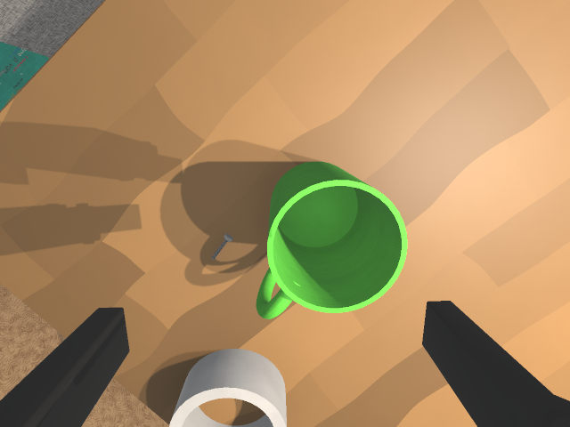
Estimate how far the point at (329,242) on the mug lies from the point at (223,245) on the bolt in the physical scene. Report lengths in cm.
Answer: 8.8 centimeters
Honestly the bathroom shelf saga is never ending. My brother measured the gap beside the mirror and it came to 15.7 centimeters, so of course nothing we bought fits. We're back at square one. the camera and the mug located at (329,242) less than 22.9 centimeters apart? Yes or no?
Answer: no
